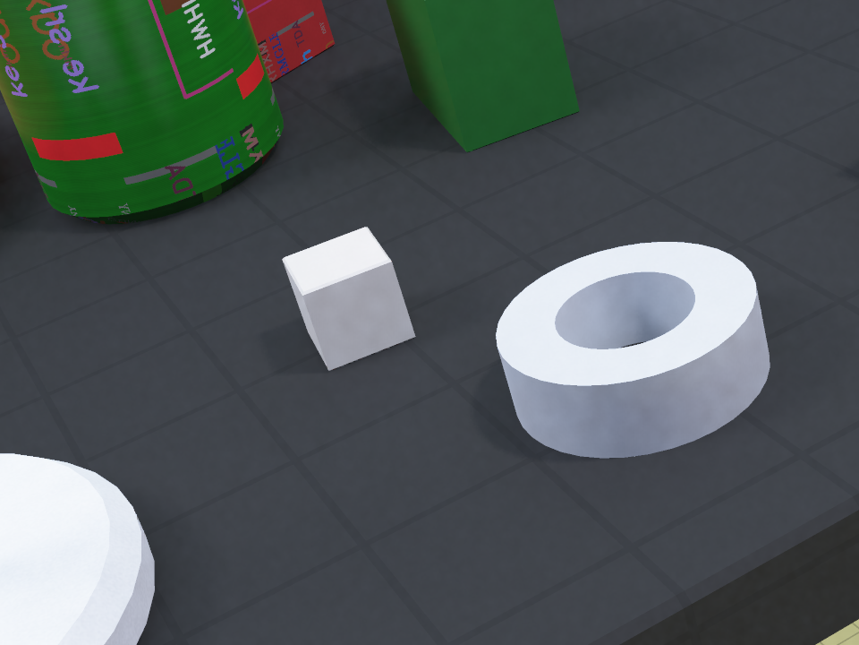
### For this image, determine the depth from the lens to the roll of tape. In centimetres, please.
About 34 centimetres.

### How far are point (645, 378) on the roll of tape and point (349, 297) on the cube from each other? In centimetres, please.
My estimate is 10 centimetres.

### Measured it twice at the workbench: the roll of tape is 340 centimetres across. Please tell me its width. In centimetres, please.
I think there's been a mix-up: it looks like 6 centimetres, not 340 centimetres.

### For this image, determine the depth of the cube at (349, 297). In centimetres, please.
The depth is 40 centimetres.

